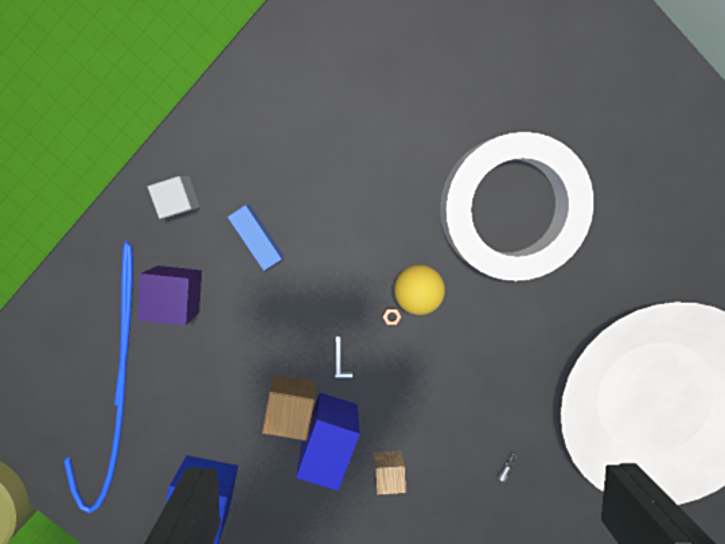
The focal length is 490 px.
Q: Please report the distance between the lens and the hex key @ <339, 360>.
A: 0.414 m
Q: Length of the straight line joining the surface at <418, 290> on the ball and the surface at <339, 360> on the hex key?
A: 0.098 m
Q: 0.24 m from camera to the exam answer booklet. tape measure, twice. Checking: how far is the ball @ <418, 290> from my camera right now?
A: 0.37 m
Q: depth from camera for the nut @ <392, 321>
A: 0.409 m
